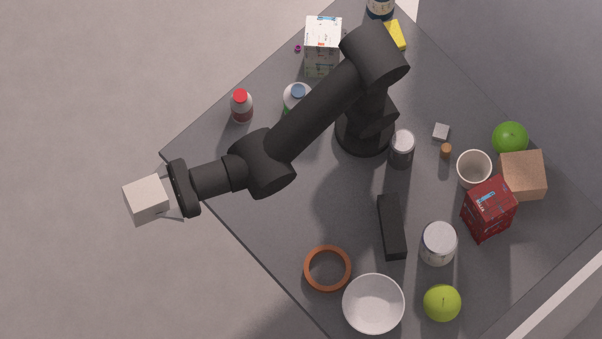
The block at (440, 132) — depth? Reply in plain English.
Close to 3.82m.
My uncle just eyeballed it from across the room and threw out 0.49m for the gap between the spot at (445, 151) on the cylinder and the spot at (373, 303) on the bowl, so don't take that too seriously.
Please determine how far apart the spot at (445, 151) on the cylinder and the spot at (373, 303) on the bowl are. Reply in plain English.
Roughly 0.35m.
